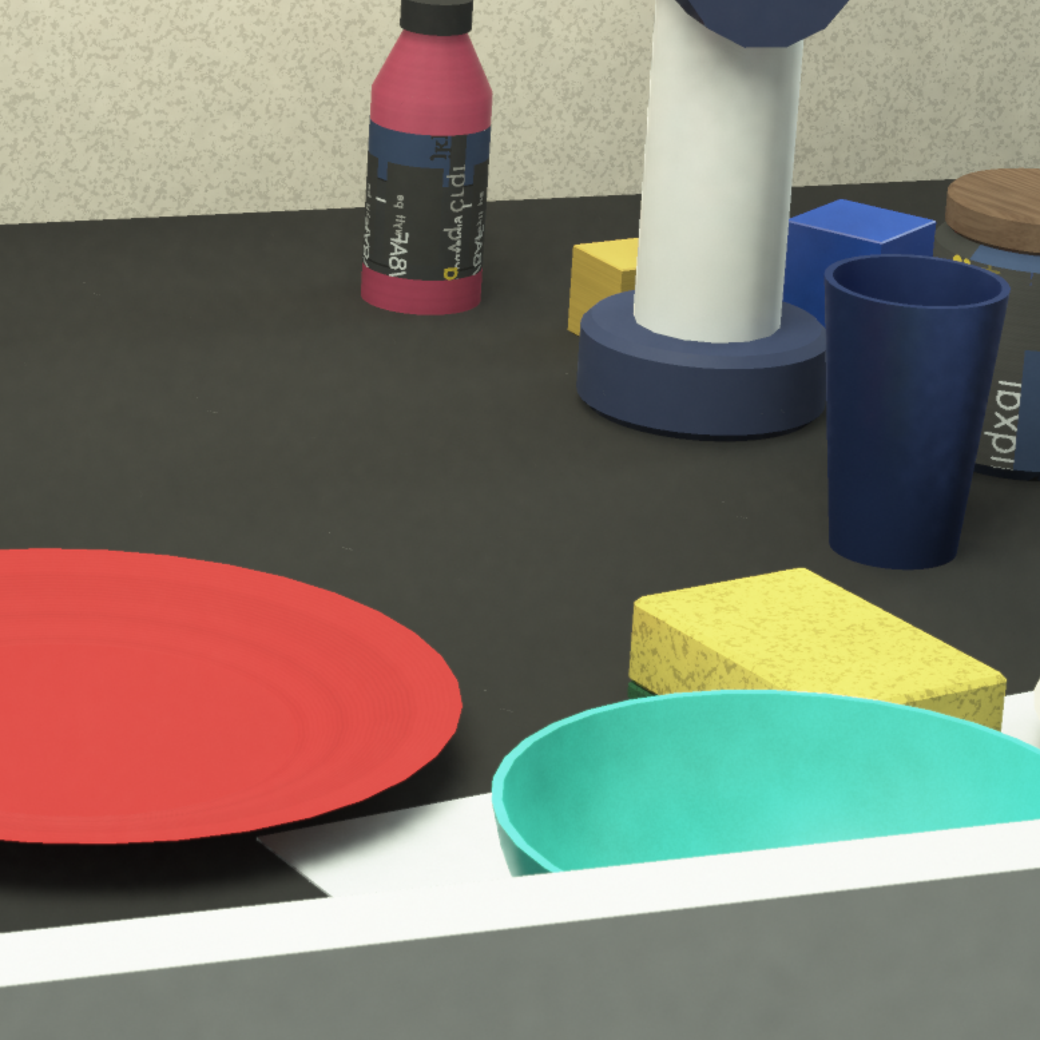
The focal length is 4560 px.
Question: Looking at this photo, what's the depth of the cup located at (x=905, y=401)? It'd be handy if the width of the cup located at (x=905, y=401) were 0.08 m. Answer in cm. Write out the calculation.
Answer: Physical span ≈ 5.7 cm
Endpoints: (826, 411), (984, 411)
Apparent span = 984 - 826 = 158 px
Depth = focal length · physical span / apparent span = 4560 · 5.7 / 158 = 164.5 cm
